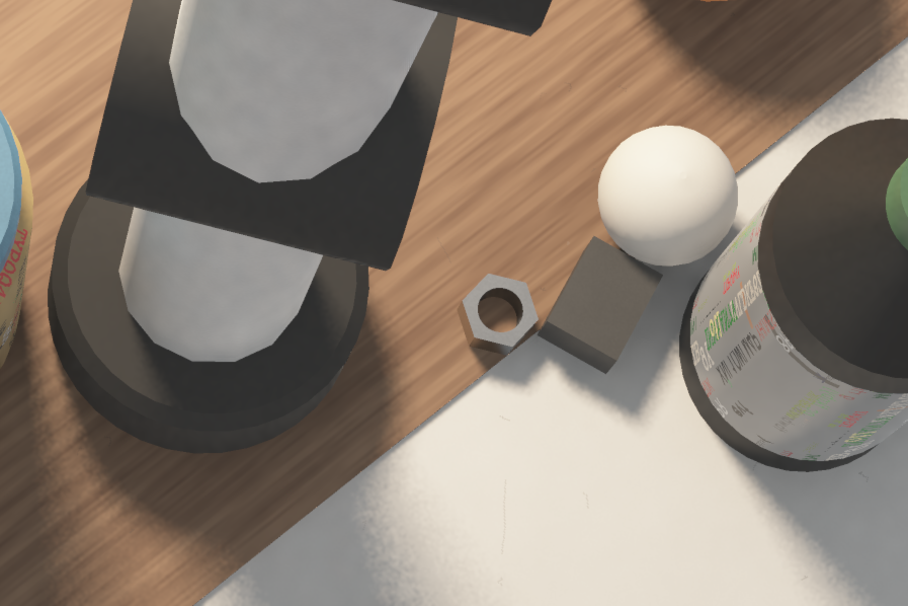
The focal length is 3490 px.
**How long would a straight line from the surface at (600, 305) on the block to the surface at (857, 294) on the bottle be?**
12cm

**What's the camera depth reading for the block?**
98.1cm

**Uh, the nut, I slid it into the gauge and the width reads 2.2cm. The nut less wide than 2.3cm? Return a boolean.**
True

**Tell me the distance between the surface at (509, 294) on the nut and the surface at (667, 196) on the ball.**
5.1cm

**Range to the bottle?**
82cm

